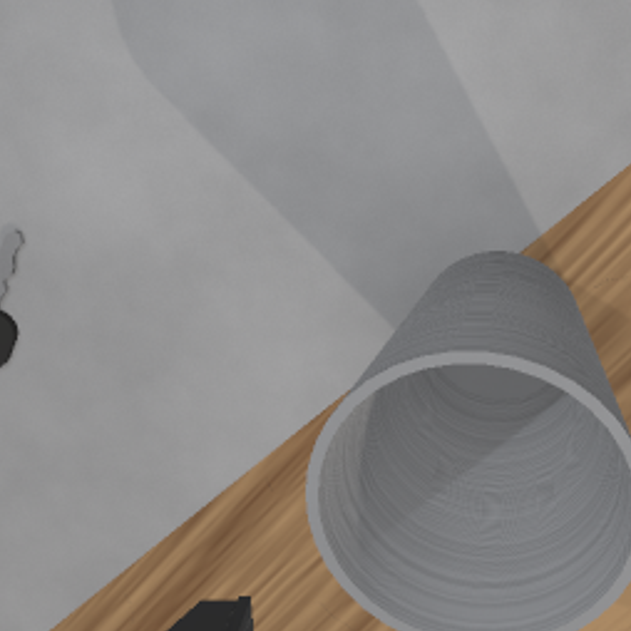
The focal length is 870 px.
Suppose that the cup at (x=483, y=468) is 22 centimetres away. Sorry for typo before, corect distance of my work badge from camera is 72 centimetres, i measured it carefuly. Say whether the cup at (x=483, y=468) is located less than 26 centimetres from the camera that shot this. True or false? true
